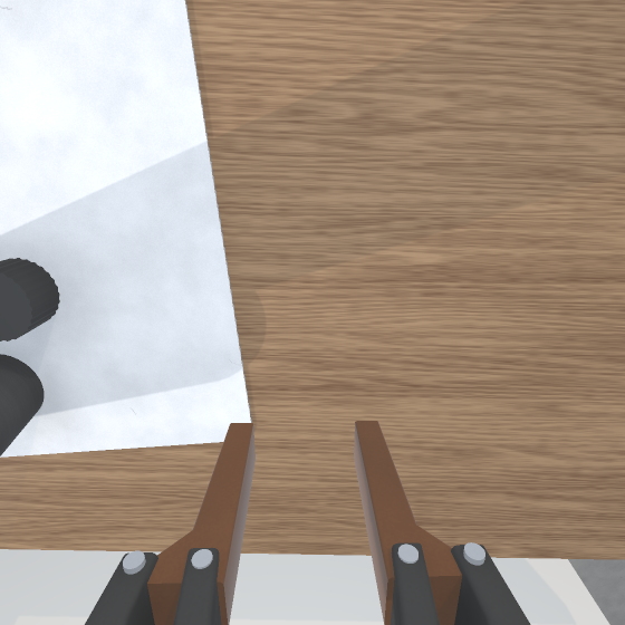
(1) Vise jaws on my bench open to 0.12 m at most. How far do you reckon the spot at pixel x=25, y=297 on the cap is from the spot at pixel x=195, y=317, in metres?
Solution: About 0.103 m.
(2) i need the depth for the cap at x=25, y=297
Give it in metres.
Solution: About 0.253 m.
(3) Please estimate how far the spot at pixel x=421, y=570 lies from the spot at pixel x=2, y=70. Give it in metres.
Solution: About 0.319 m.
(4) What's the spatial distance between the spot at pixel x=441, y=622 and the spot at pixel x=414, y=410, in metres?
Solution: About 0.23 m.
